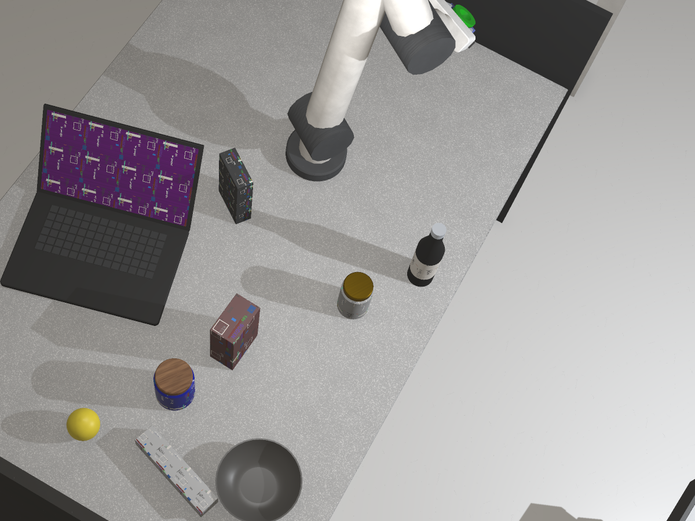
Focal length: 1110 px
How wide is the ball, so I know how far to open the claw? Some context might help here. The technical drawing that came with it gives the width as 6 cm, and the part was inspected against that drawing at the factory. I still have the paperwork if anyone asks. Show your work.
Real size ≈ 6.0 cm, as given
No estimate is needed, so the answer is 6.0 cm.
